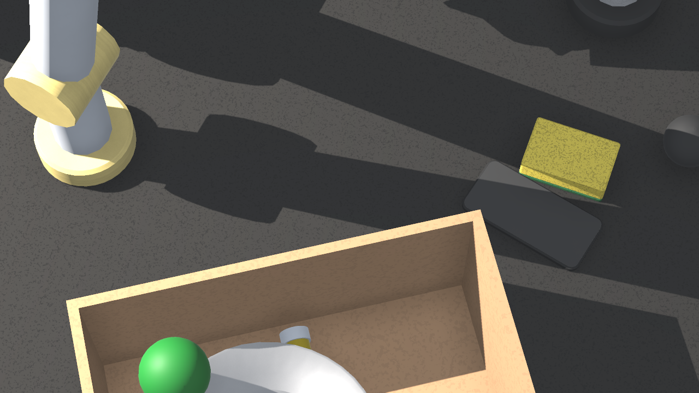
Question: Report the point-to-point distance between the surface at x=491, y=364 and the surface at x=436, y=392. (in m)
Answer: 0.07

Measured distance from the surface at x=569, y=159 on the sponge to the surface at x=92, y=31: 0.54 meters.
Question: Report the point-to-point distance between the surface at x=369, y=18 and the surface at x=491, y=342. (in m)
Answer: 0.44

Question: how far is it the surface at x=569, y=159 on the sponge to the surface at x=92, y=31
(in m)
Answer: 0.54

